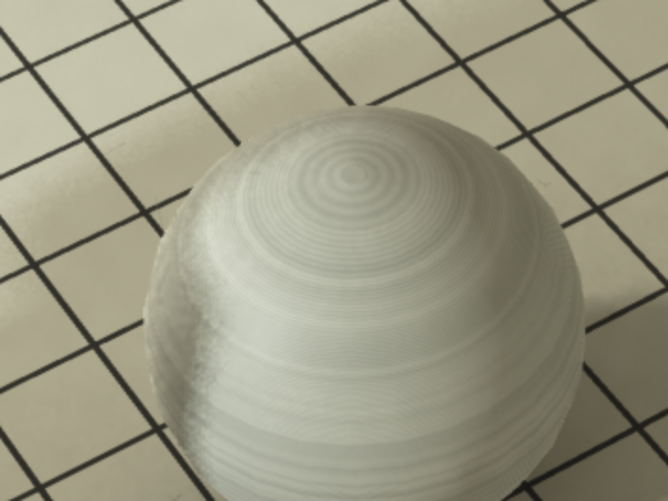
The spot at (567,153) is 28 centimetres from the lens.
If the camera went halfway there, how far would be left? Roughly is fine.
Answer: That would be 14 centimetres.
